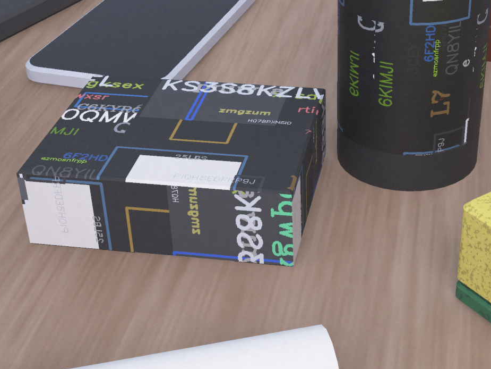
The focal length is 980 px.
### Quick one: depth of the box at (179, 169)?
Approximately 0.311 m.

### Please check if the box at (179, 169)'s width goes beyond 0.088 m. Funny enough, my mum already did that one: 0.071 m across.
Nope.

